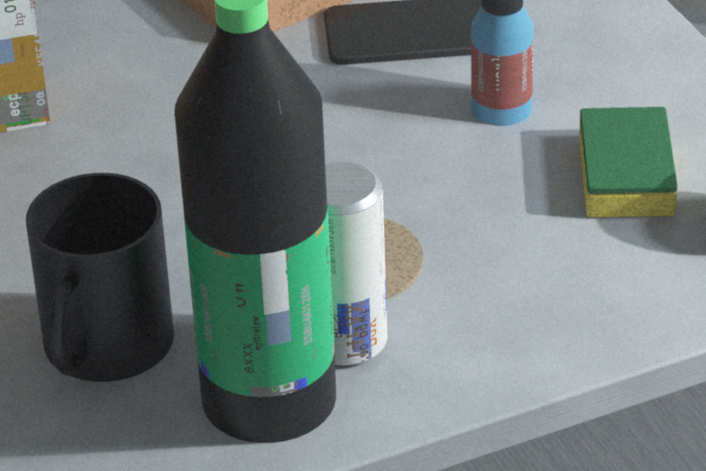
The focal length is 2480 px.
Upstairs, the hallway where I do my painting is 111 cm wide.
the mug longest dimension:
14 cm
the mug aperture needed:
9 cm
